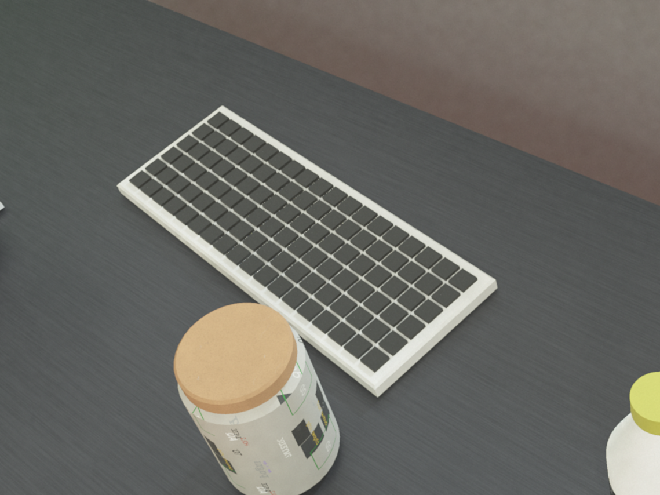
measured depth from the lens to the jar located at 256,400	71 cm.
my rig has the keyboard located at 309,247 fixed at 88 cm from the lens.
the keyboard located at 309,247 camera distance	88 cm.
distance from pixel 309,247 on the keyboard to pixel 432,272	10 cm.
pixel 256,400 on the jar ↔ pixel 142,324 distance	24 cm.
